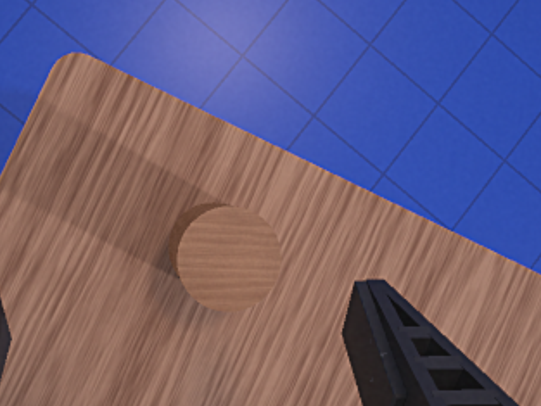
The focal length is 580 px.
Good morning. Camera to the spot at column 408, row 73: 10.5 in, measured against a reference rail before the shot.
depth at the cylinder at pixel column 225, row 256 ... 8.2 in
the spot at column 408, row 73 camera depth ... 10.5 in
